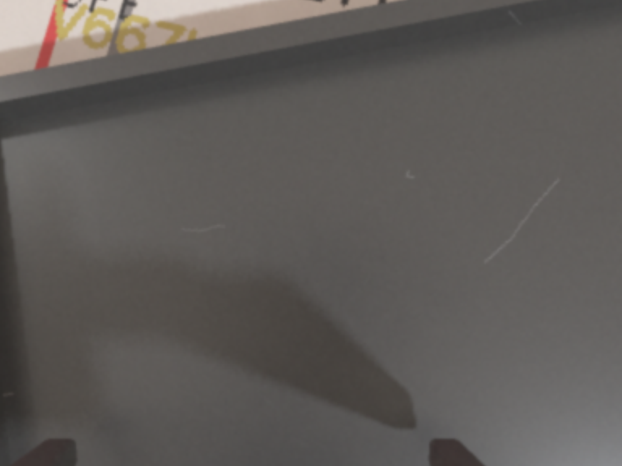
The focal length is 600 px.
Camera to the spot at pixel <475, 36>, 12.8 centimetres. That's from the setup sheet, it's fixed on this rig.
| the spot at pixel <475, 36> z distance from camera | 12.8 centimetres. |
